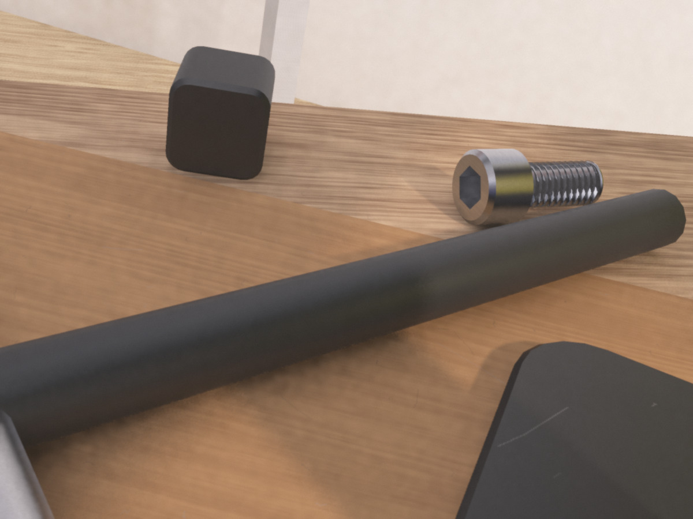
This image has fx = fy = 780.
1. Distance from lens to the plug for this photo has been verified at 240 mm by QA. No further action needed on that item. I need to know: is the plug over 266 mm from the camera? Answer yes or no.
no
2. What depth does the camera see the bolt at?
246 mm
